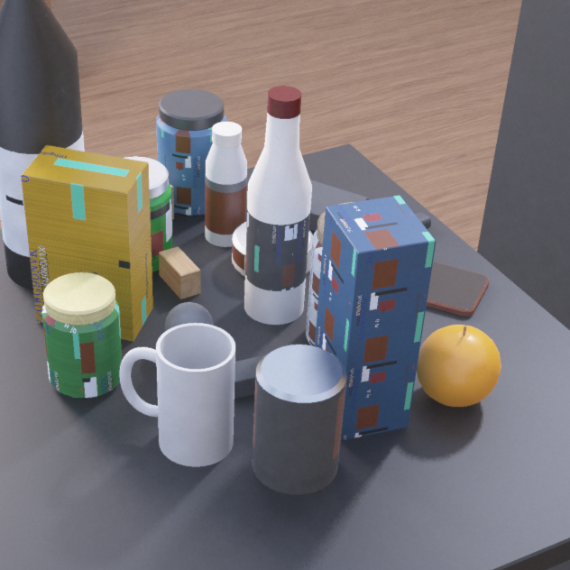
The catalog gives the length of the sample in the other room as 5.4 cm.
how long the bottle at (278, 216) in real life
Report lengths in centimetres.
23.5 cm
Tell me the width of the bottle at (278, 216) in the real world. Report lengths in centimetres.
5.9 cm
